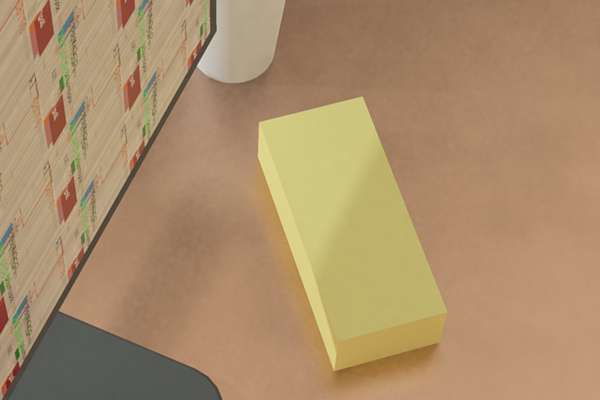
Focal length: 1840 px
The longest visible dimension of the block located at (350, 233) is 14.2 cm.
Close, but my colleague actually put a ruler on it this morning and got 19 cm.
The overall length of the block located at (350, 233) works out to 19 cm.
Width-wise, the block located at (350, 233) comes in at 8.9 cm.
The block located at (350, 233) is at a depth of 128.9 cm.
